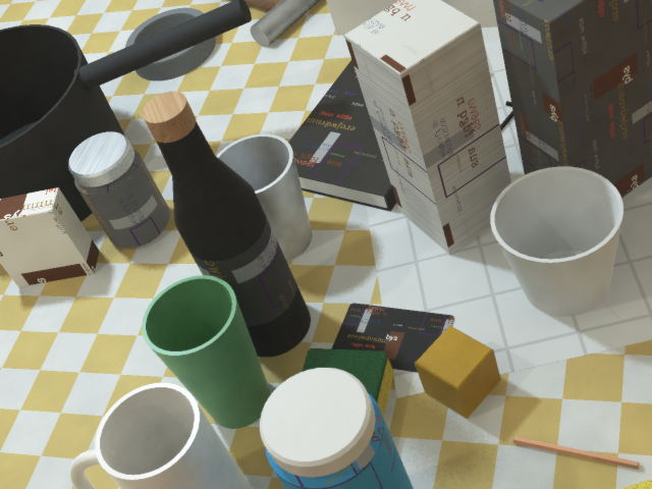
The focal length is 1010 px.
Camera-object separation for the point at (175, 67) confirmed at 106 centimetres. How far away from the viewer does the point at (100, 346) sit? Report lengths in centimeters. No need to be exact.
The z-distance from the camera to the point at (100, 346) is 84 centimetres.
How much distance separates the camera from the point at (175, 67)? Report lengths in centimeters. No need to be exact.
Along the camera's viewing axis, the point at (175, 67) is 106 centimetres out.
